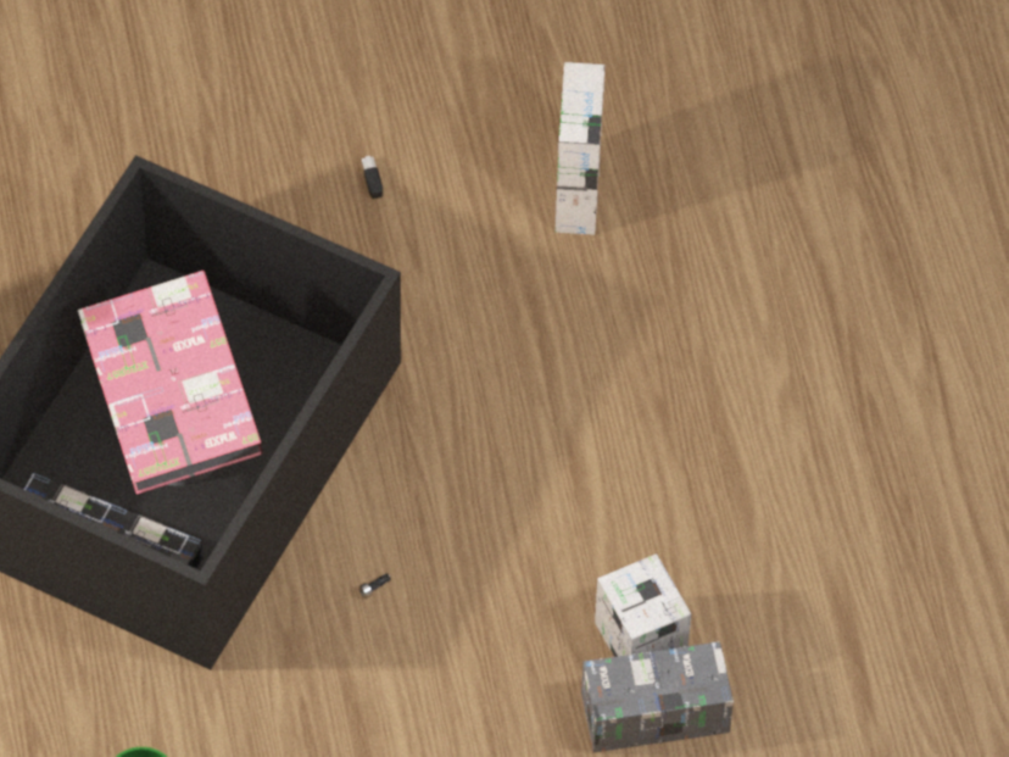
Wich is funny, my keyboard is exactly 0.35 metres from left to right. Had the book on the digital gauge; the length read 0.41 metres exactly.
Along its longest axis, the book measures 0.41 metres.
